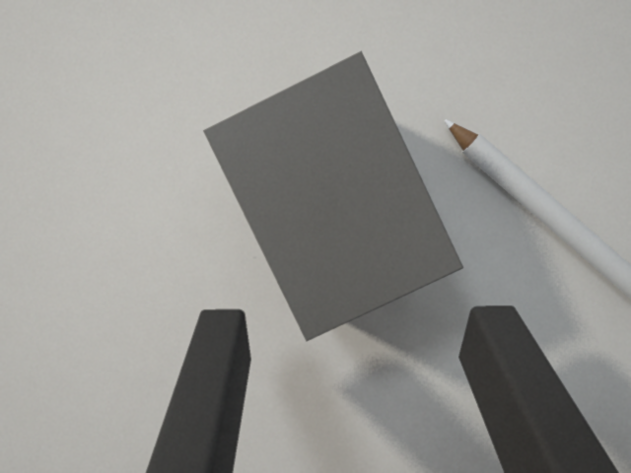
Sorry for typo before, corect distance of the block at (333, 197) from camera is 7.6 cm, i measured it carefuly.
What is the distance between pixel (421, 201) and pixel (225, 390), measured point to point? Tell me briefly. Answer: Straight line: 4.8 cm.
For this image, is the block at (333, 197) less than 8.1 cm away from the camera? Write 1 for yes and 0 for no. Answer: 1
